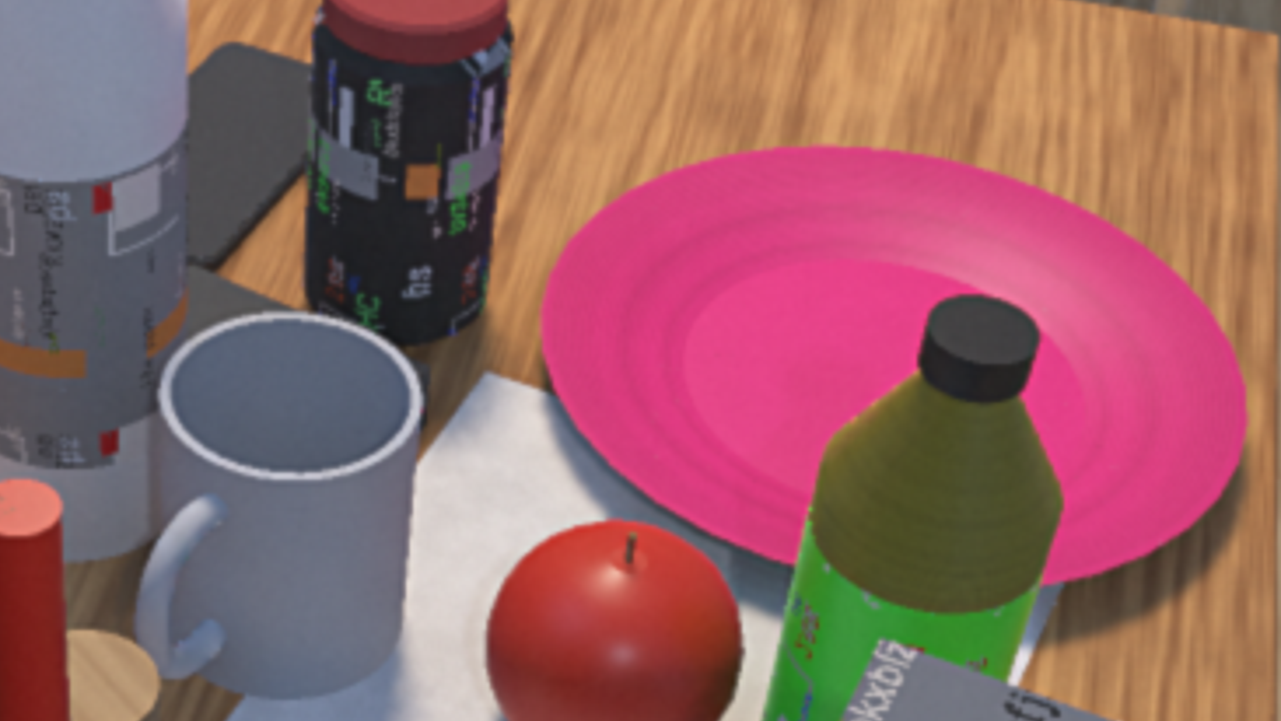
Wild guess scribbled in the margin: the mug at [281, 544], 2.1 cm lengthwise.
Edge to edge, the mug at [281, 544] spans 7.5 cm.
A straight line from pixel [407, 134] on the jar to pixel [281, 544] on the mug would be 18.1 cm long.
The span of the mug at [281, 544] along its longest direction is 11.9 cm.
